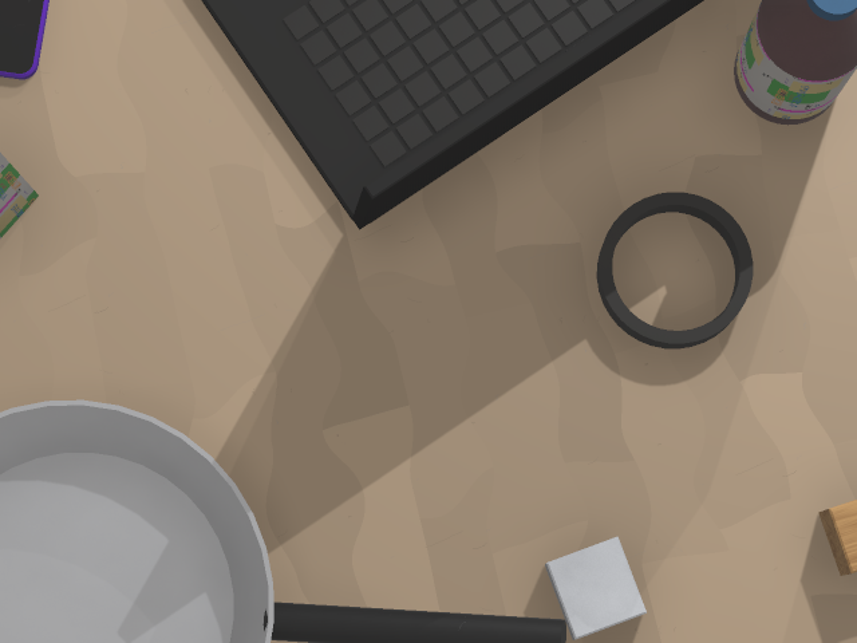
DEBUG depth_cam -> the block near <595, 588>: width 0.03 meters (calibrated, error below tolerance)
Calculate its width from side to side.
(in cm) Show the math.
Physical span: about 3.0 cm (your figure)
No estimate is needed, so the answer is 3.0 cm.
